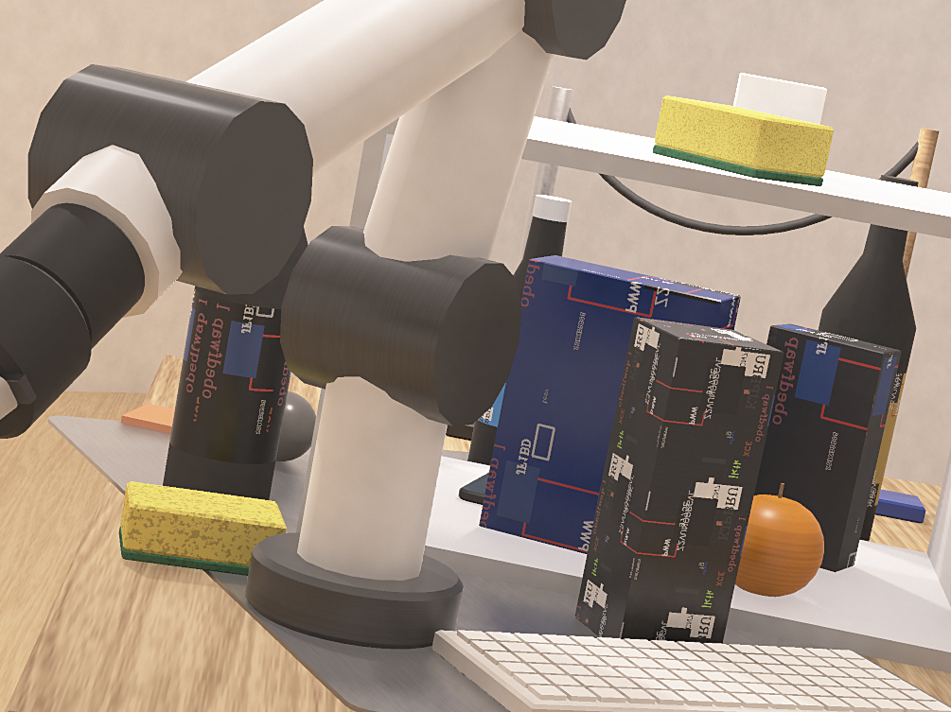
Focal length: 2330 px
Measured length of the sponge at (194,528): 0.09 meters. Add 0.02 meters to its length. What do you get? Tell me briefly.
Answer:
Going by the figure you gave, it's 0.11 meters.
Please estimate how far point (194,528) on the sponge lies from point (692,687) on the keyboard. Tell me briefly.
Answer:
I get 0.33 meters.
